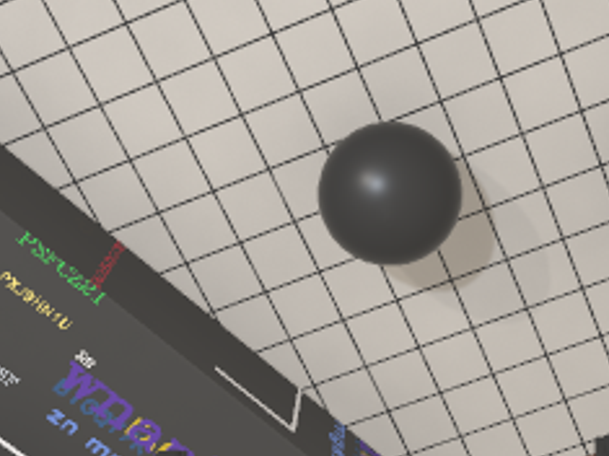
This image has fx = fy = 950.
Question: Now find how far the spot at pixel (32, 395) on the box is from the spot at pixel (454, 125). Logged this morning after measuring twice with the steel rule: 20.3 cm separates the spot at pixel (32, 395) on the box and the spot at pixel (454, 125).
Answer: 20.3 cm.

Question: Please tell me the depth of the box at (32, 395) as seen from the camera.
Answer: About 40.3 cm.

